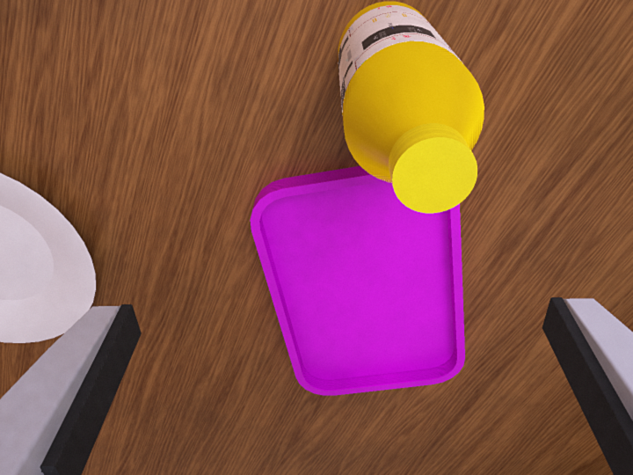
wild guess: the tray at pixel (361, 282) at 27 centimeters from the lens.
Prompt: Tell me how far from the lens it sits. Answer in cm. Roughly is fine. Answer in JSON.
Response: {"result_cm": 42}

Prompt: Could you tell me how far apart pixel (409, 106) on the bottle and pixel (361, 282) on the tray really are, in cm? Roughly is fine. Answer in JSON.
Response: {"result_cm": 24}

